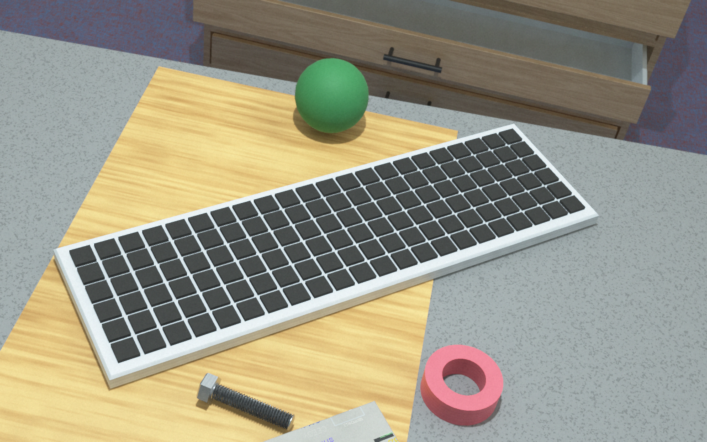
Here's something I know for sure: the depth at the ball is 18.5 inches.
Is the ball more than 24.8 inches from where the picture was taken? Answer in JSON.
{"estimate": false}

